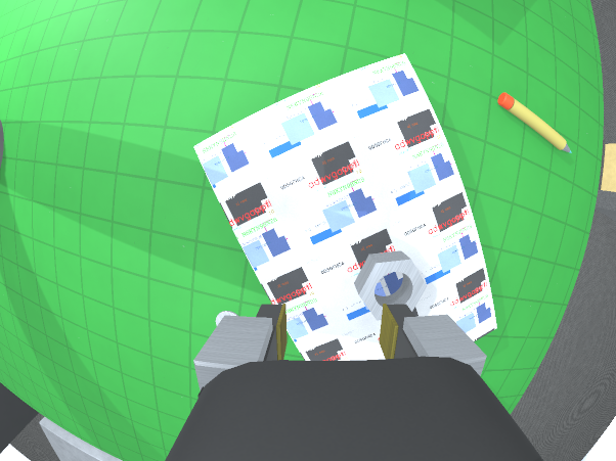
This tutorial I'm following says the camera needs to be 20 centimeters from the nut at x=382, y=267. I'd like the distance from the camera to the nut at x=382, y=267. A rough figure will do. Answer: About 17 centimeters.
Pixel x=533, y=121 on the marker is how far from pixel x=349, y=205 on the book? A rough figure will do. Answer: About 18 centimeters.
